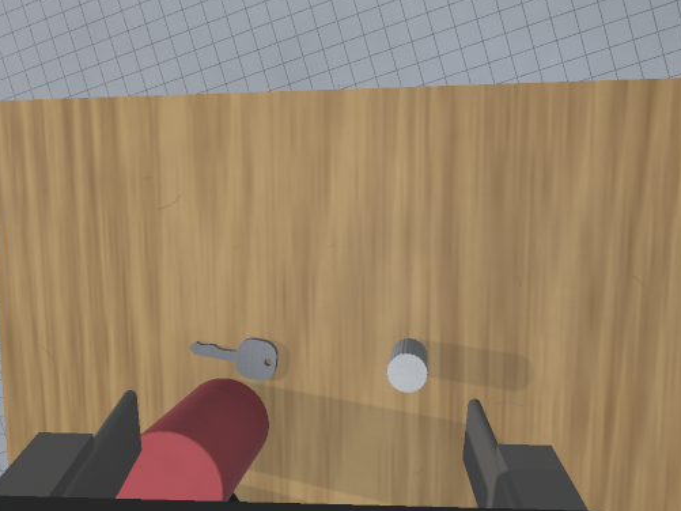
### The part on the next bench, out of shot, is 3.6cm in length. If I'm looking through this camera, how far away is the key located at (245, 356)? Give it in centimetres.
29.2cm.

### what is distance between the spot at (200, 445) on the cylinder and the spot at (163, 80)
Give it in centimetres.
17.9cm.

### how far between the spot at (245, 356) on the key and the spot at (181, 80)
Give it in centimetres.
14.5cm.

